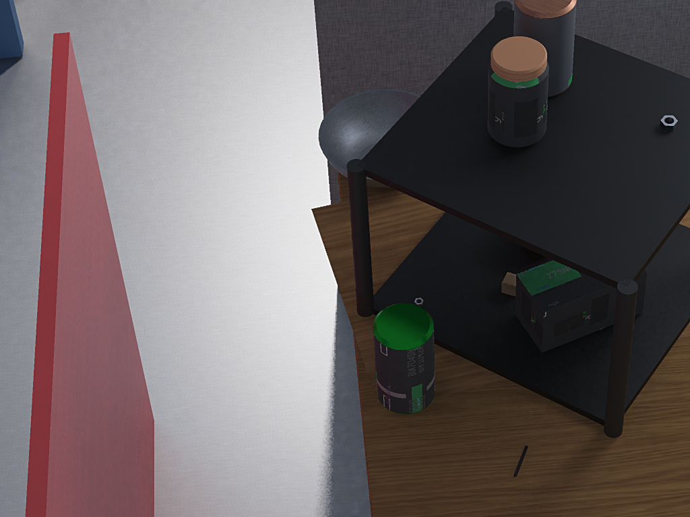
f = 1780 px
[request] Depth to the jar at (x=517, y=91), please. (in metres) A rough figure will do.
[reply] 1.9 metres
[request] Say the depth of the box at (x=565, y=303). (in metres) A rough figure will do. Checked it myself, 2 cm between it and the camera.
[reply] That 2 cm doesn't fit this picture. I'd estimate 2 metres.
